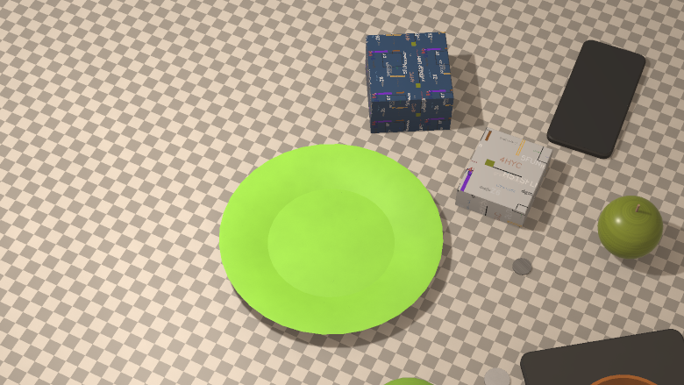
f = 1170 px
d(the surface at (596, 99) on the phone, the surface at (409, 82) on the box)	20.5 cm
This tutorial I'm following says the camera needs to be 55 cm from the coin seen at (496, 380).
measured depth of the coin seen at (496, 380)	108.5 cm
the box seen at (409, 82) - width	8.5 cm
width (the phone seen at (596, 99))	6.9 cm
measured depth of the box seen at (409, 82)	118.5 cm
